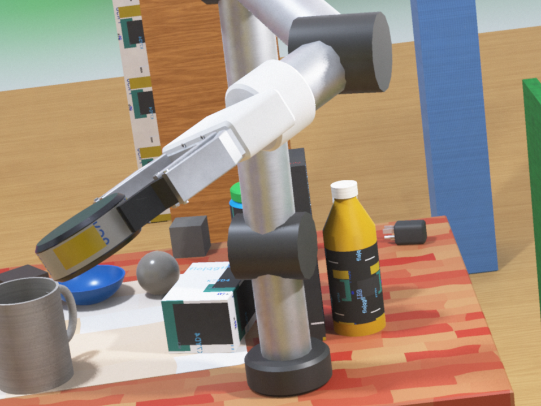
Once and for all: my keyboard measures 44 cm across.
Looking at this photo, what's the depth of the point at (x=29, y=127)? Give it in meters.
Approx. 5.87 m

